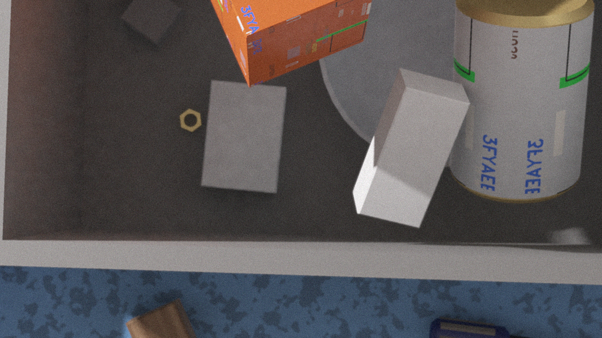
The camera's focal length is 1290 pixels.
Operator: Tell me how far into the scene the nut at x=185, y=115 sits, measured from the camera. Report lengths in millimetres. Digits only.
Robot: 820
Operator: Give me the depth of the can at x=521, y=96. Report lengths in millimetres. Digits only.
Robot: 681
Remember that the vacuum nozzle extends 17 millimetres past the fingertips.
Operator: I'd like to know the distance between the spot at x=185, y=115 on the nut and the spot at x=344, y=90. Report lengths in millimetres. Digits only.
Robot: 104
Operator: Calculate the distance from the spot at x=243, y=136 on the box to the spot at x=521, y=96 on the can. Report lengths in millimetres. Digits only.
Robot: 188
